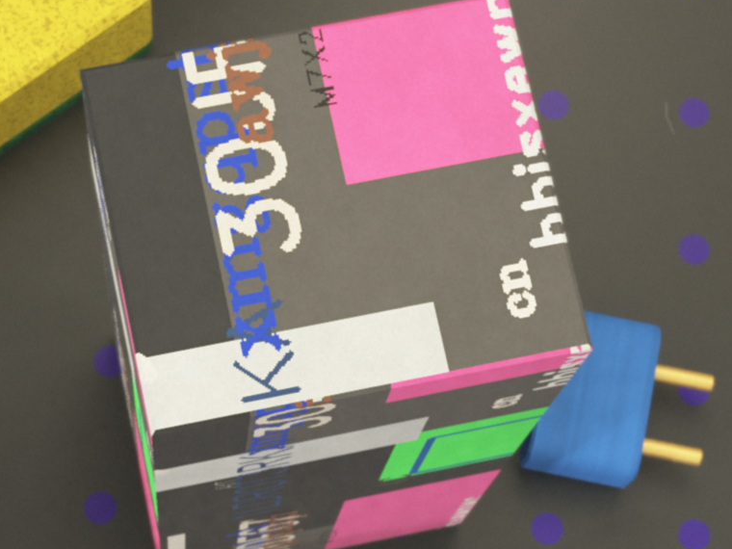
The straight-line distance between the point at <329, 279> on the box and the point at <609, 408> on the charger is 19.9 centimeters.
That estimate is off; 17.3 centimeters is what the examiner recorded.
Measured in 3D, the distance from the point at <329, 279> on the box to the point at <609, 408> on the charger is 17.3 centimeters.
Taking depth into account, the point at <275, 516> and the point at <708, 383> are 11.8 centimeters apart.
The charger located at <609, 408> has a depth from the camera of 51.1 centimeters.
